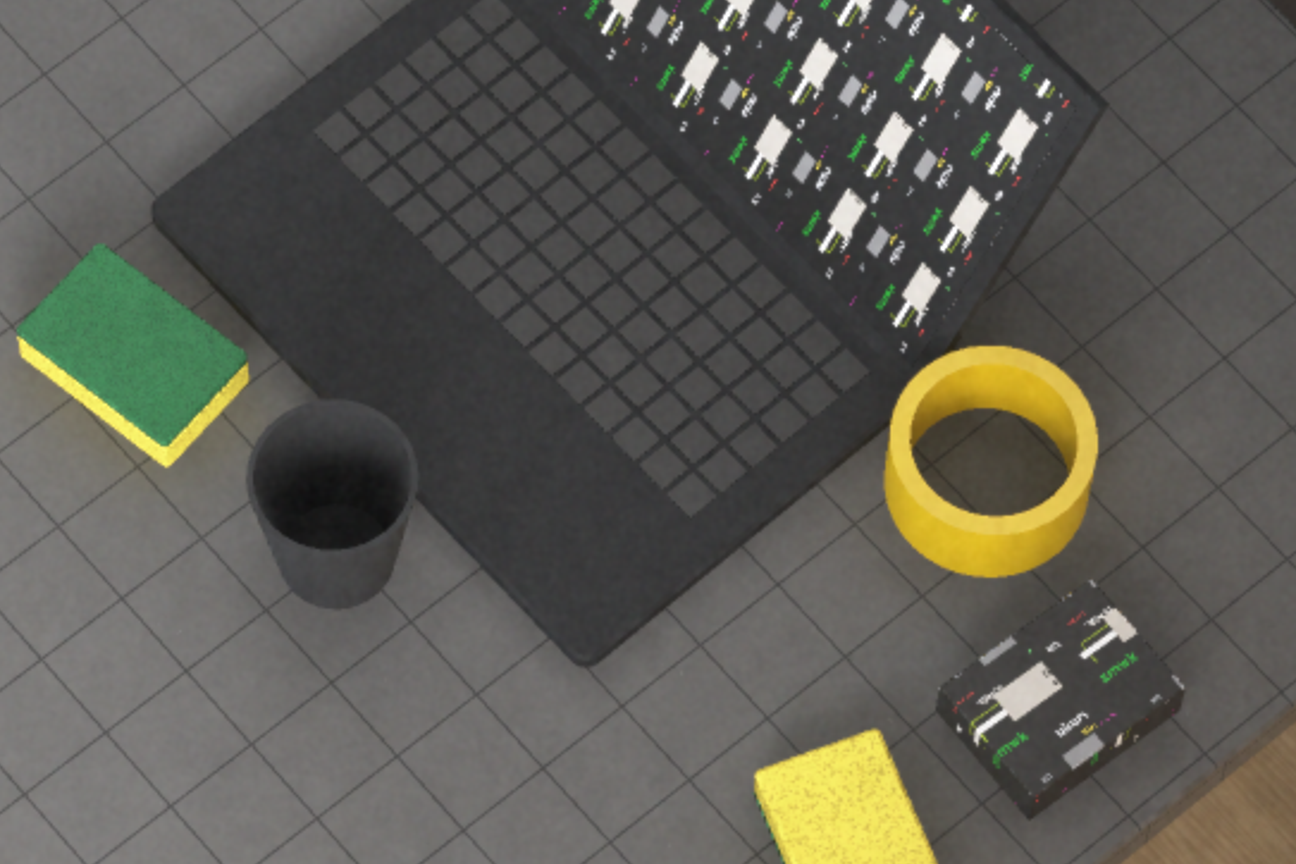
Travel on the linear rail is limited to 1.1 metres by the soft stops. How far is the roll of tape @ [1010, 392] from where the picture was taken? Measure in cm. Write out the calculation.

Actual size ≈ 9.2 cm
Endpoints: (887, 441), (1089, 481)
Size in pixels = √((1089 - 887)² + (481 - 441)²) = 206 px
Focal length ≈ 6740 px
Depth = focal length × actual size / size in pixels = 6740 × 9.2 / 206 = 301.0 cm
